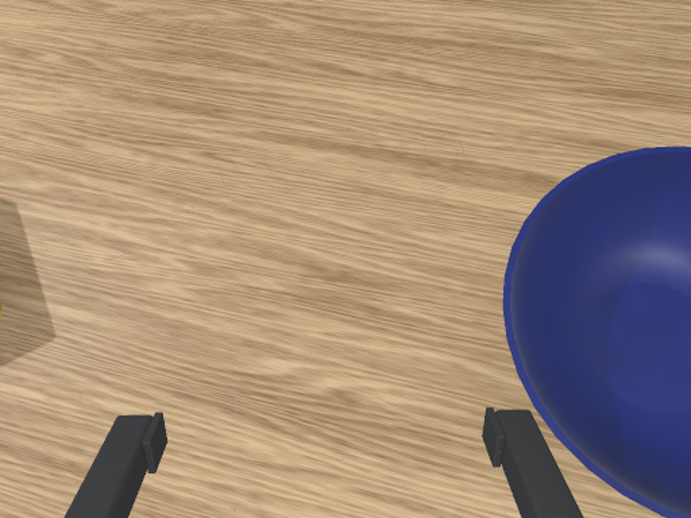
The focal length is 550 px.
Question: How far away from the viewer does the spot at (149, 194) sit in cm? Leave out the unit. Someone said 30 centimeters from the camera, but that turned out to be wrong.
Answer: 31

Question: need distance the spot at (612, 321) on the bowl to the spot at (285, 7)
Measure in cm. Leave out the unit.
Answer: 27

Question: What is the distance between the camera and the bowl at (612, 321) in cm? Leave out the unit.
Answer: 26

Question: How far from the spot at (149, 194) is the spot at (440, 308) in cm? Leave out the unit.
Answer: 18

